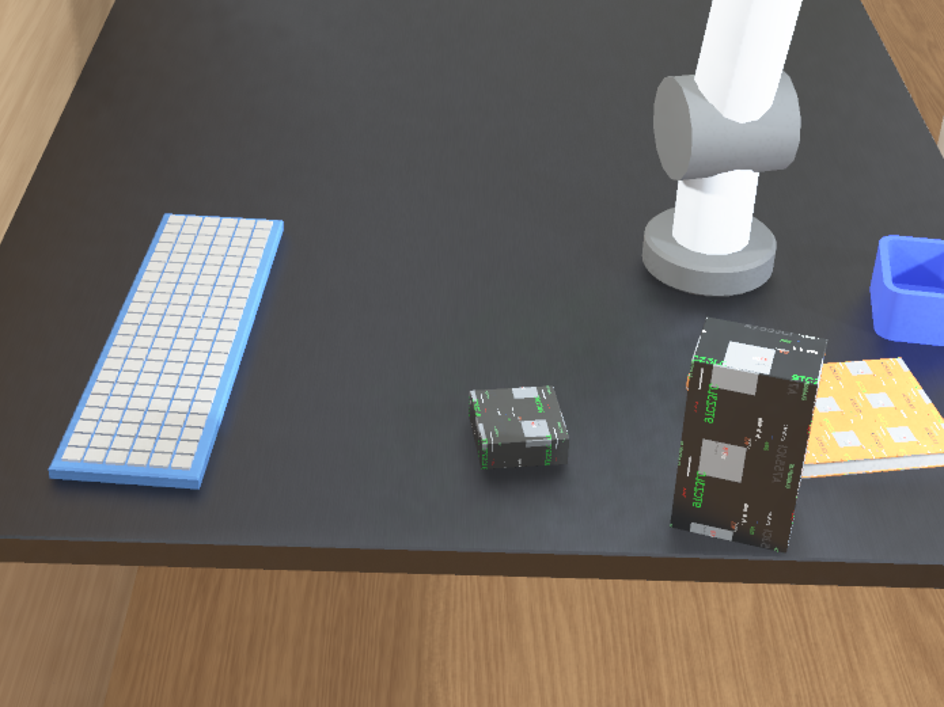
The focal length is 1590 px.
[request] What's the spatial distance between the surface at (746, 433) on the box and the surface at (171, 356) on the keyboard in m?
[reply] 0.54 meters
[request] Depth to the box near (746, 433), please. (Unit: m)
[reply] 1.24 meters
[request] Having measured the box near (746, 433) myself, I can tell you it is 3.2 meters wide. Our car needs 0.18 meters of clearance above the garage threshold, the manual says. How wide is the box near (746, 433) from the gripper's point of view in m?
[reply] 3.2 meters can't be right. It looks like about 0.1 meters.
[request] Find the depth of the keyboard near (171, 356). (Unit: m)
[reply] 1.48 meters
